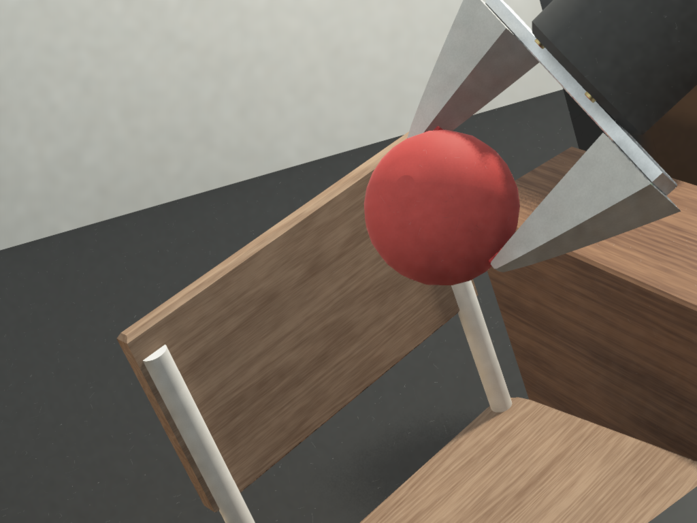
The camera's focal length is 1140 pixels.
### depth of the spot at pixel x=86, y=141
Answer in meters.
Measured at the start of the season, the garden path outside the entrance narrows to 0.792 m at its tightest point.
3.586 metres.

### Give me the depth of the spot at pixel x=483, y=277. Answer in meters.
2.639 metres.

